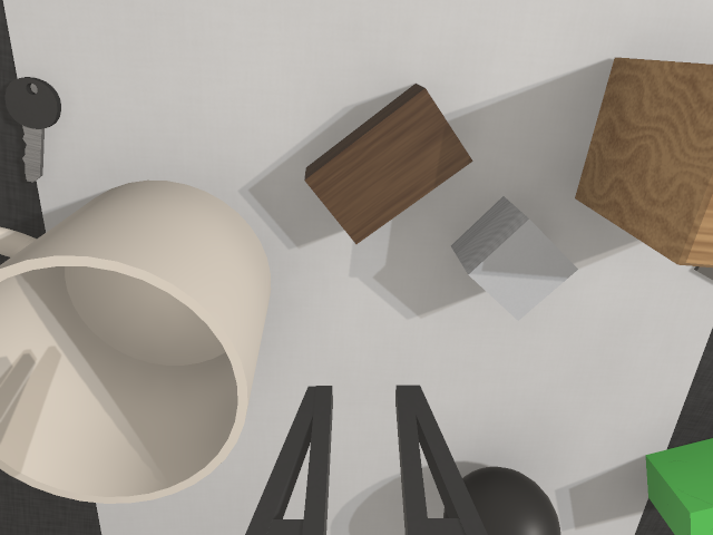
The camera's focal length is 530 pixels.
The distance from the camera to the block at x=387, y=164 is 19.5 cm.
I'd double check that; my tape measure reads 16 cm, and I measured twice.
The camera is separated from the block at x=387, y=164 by 16 cm.
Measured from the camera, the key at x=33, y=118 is 16.2 cm away.
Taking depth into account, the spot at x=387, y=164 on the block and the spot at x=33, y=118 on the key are 10.9 cm apart.
